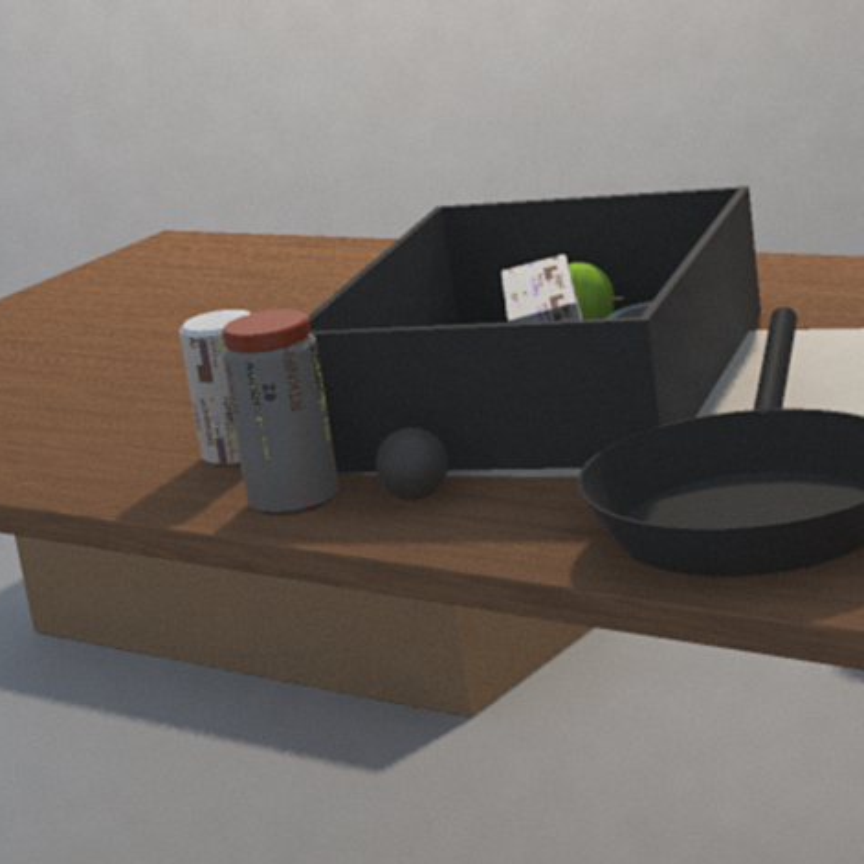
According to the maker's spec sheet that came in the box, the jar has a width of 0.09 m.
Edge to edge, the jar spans 0.09 m.
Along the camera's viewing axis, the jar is 2.24 m out.
